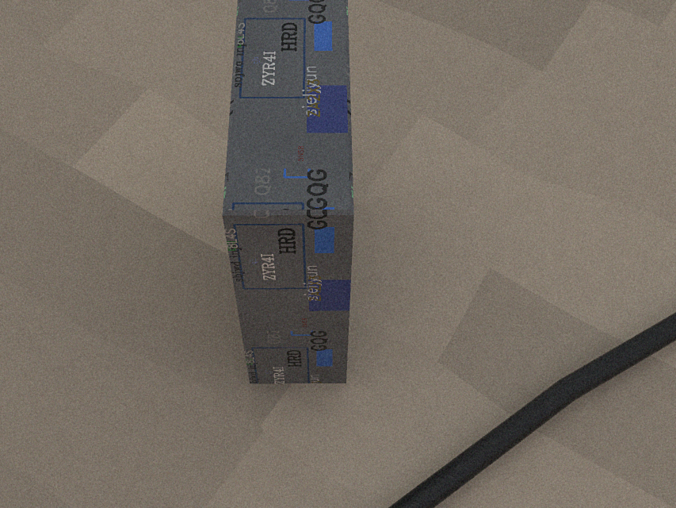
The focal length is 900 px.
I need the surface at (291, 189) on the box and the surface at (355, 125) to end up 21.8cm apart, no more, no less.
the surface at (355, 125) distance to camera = 30.1cm
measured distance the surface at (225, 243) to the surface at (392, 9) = 11.9cm
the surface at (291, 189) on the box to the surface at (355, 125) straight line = 12.2cm
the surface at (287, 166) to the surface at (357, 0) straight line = 16.7cm
